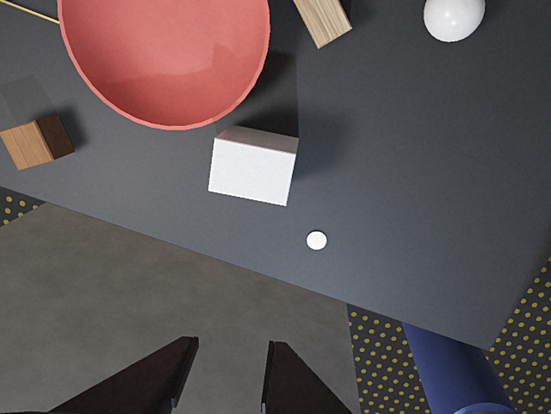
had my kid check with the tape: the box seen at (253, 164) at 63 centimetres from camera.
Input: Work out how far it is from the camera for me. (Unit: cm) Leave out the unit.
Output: 63
